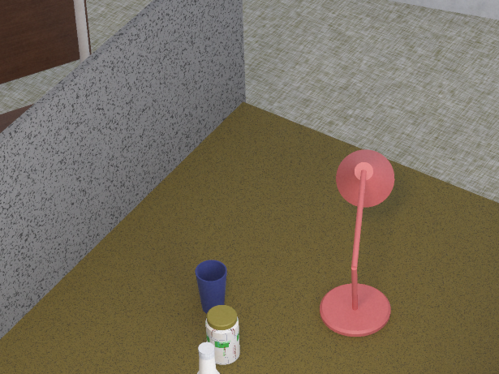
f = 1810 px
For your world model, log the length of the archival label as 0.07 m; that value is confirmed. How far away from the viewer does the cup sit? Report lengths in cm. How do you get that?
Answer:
Actual size ~ 9.4 cm
Endpoints: (209, 260), (217, 304)
Size in pixels = sqrt((217 - 209)**2 + (304 - 260)**2) = 45 px
Distance = focal length * actual size / size in pixels = 1810 * 9.4 / 45 = 378.1 cm
